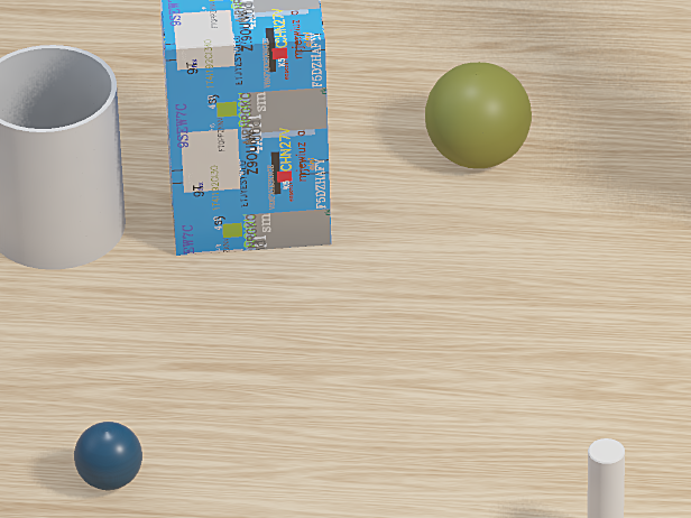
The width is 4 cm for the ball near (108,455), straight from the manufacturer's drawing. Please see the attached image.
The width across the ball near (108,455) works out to 4 cm.
